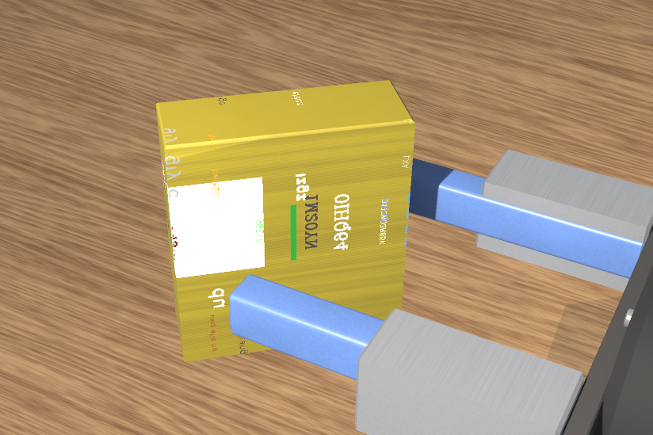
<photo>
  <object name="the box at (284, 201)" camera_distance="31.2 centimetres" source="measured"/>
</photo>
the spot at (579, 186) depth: 33.1 centimetres
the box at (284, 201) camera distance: 31.2 centimetres
